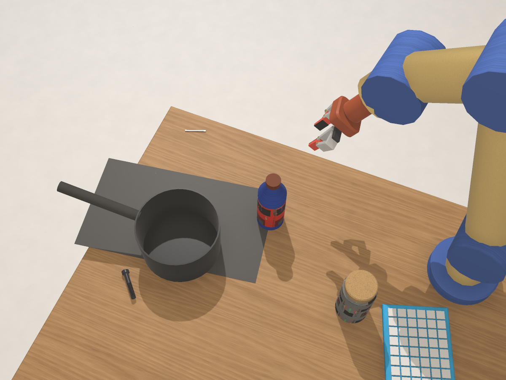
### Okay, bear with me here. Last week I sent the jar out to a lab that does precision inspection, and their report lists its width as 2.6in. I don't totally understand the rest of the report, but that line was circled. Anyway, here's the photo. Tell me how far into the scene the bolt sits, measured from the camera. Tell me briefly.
The depth of the bolt is 52in.

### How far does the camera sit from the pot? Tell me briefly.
The pot has a depth from the camera of 54.8in.

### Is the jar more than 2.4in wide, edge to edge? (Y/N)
Y

